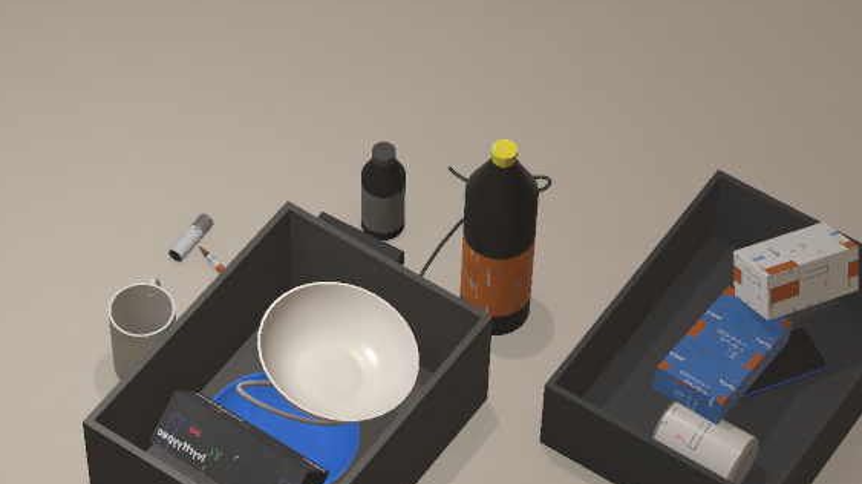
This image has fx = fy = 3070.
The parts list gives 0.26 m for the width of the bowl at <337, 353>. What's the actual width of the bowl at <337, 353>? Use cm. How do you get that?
Physical size = 26.0 cm (given)
Answer: 26.0 cm
